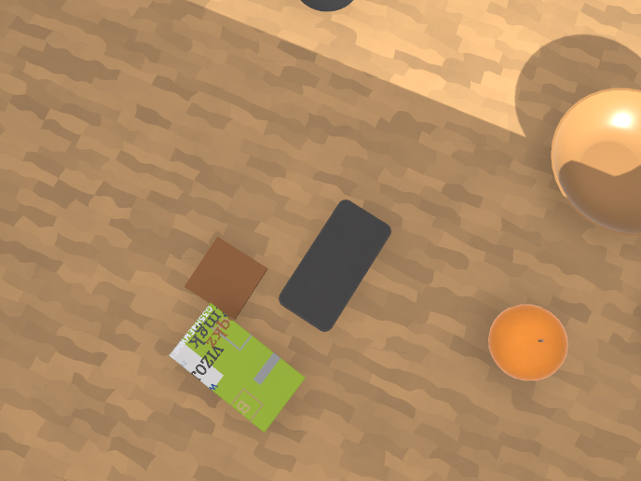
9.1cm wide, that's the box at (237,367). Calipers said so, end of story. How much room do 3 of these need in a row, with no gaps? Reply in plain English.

That would be 27.3cm.

